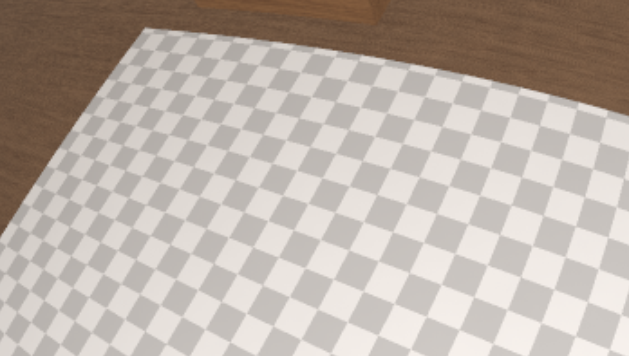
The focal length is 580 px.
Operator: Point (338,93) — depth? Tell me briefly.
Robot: The depth is 39.8cm.
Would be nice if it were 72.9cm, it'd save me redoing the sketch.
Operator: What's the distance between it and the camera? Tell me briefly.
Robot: Its depth is about 39.8cm.
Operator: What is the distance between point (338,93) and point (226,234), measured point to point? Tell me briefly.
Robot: It comes to 12.4cm.
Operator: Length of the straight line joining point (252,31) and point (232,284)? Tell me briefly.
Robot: That's roughly 149.7cm.
